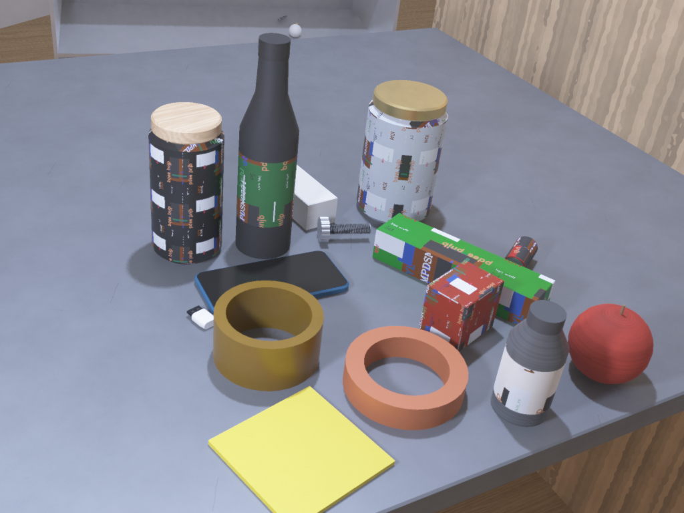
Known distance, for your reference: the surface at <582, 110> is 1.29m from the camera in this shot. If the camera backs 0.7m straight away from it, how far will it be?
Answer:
1.99m
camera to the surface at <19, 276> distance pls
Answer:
0.8m
